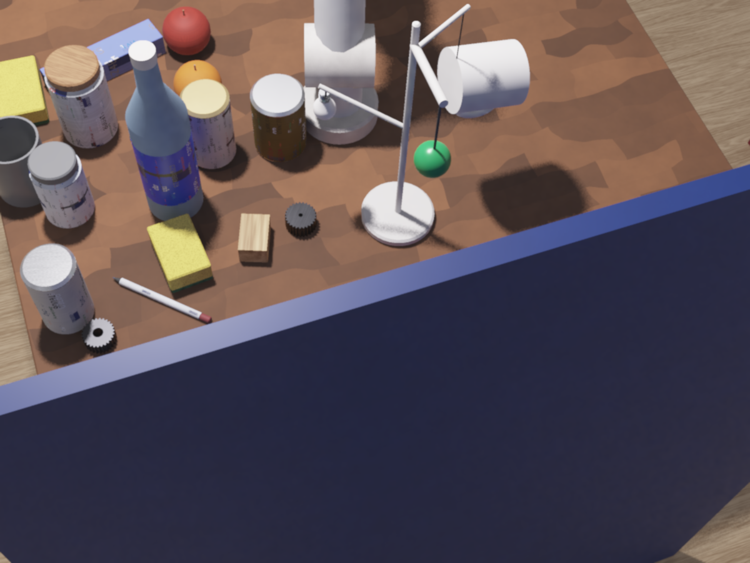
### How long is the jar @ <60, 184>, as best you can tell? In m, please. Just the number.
0.12

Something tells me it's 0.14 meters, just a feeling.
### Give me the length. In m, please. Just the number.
0.12

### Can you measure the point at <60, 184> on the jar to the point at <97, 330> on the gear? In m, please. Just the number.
0.19

